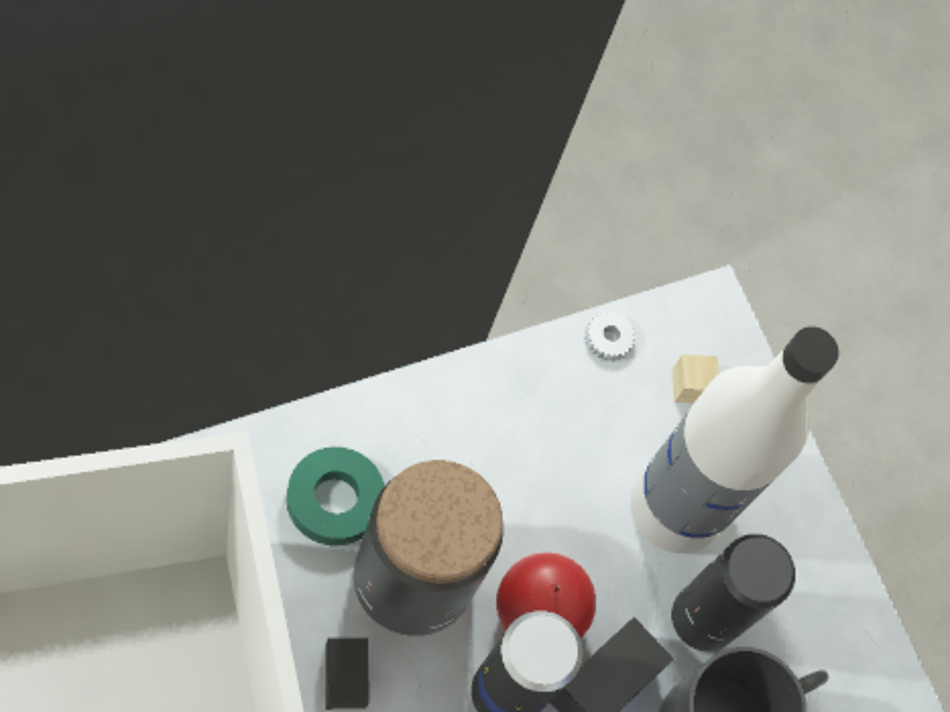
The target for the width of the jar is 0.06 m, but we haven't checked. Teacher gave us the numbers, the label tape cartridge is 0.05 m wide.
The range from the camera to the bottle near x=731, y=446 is 1.057 m.
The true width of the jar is 0.084 m.
